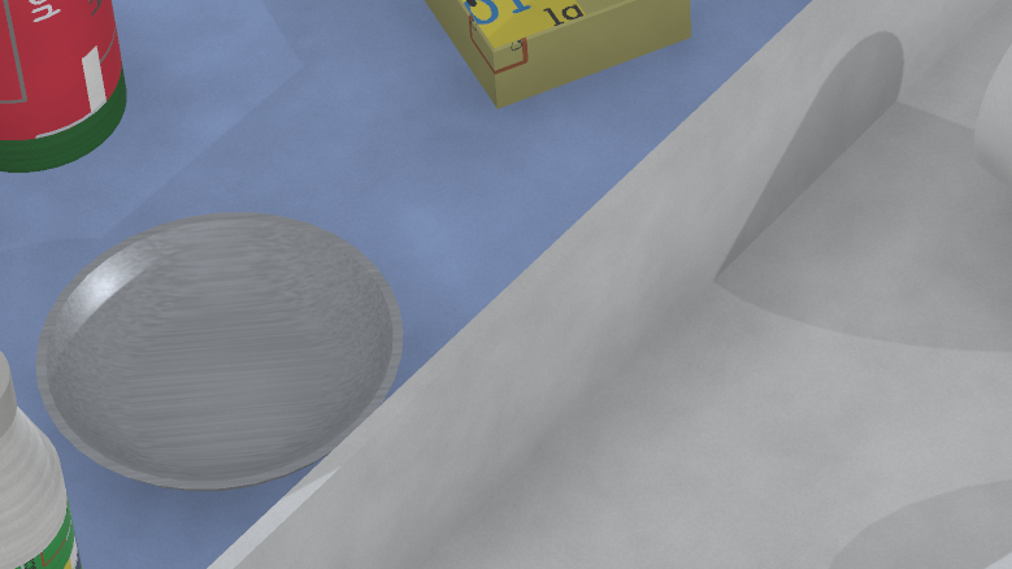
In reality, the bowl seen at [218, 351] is 109mm wide.
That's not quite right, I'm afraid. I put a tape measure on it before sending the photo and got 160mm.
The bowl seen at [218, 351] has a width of 160mm.
